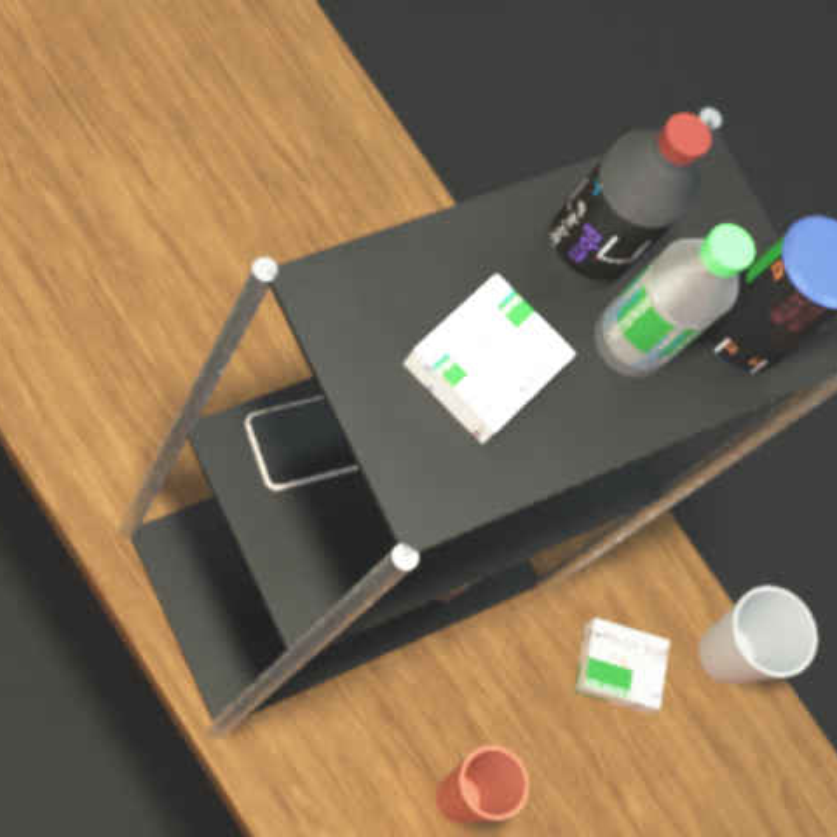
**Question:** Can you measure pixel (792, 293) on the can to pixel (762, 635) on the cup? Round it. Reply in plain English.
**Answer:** About 0.78 meters apart.

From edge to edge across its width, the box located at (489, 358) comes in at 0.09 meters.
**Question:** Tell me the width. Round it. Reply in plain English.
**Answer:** 0.09 meters wide.

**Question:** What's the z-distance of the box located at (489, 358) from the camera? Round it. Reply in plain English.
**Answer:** The camera is 1.15 meters from the box located at (489, 358).

